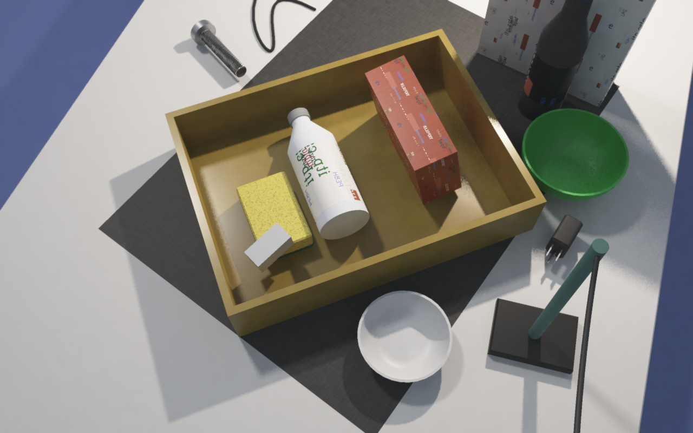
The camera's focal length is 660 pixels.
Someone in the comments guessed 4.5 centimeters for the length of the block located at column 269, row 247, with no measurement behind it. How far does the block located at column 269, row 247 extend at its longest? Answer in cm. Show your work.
Distance from the camera ≈ 77.9 cm
Endpoints: (253, 262), (286, 232)
Size in the image = √((286 - 253)² + (262 - 232)²) = 45 px
Actual size = distance from the camera · size in the image / focal length = 77.9 · 45 / 660 = 5.3 cm
